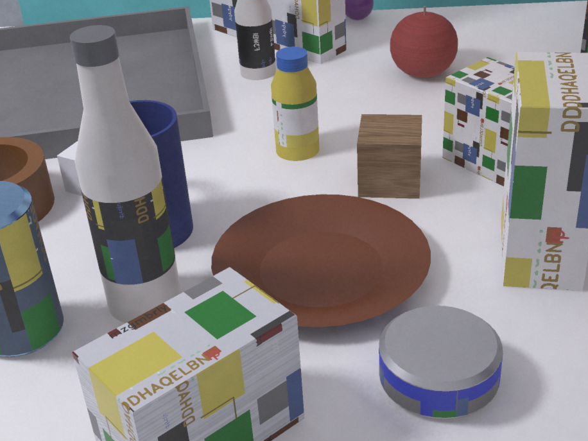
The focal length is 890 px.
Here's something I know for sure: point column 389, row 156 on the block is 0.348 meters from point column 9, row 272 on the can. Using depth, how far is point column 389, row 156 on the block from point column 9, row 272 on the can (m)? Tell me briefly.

Straight line: 0.348 meters.

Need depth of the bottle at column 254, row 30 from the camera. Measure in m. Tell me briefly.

1.02 meters from the camera.

